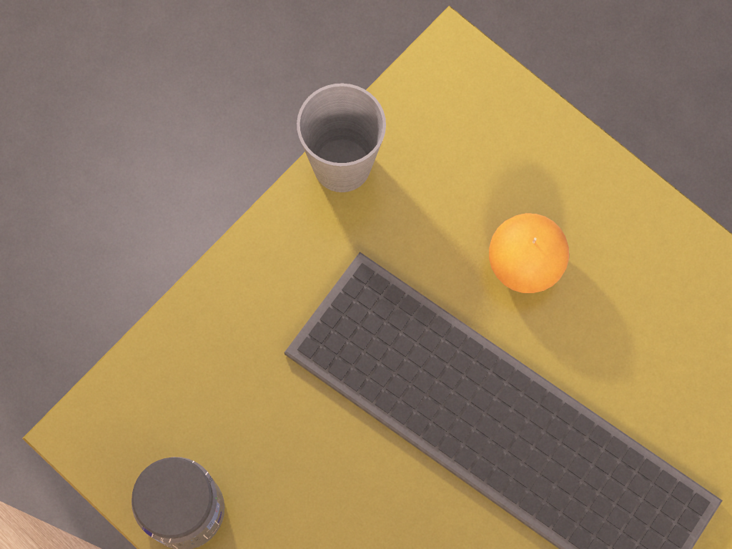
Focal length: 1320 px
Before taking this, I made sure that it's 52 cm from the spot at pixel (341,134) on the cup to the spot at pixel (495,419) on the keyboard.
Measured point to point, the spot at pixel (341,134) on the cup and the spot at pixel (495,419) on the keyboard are 52 cm apart.
